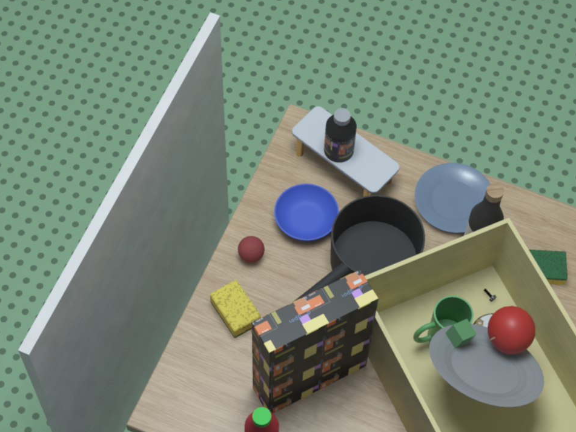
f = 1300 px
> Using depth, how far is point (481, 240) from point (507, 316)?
Around 0.17 m
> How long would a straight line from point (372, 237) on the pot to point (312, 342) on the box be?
Around 0.41 m
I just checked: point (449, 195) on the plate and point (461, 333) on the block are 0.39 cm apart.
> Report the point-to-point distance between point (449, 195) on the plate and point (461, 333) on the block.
0.39 cm can't be right. It looks like about 0.39 m.
